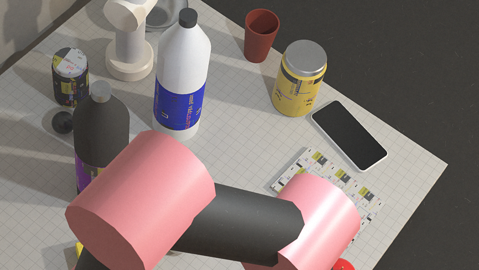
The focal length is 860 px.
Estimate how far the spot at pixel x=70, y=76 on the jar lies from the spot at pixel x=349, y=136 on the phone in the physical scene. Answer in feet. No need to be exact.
Approximately 2 feet
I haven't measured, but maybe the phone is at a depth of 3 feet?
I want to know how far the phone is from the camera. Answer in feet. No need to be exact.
Approximately 5 feet
